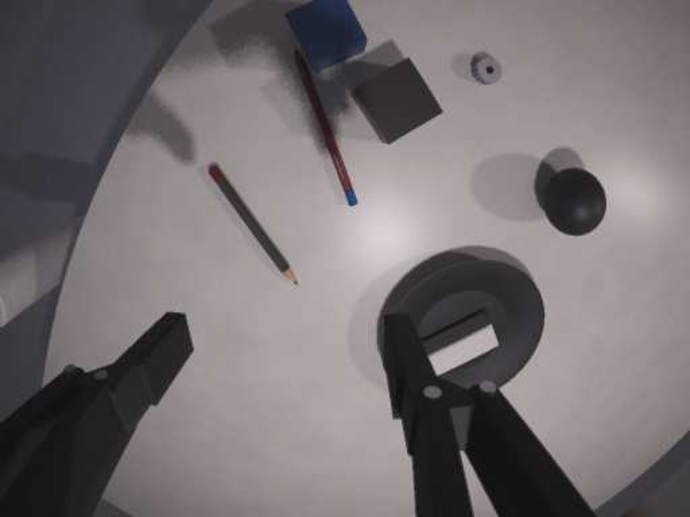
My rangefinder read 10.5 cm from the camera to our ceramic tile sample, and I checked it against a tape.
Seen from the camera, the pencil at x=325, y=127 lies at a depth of 24.3 cm.
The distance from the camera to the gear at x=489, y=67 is 22.3 cm.
